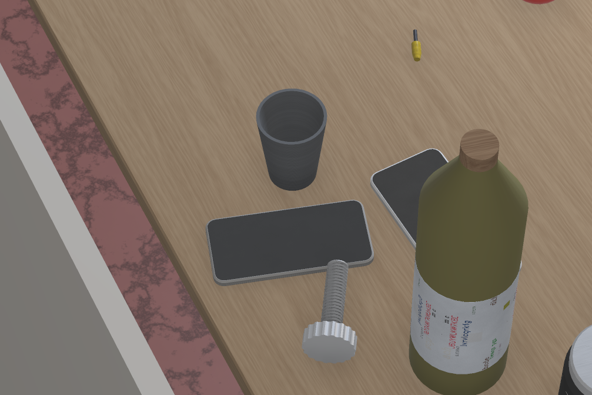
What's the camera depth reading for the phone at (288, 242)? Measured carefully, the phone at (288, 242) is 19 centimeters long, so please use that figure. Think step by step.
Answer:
True size ≈ 19.0 cm (as stated)
Edges: (209, 254), (368, 231)
Apparent size = √((368 - 209)² + (254 - 231)²) = 161 px
Focal length ≈ 1970 px
Distance from the camera = focal length × true size / apparent size = 1970 × 19.0 / 161 = 232.5 cm
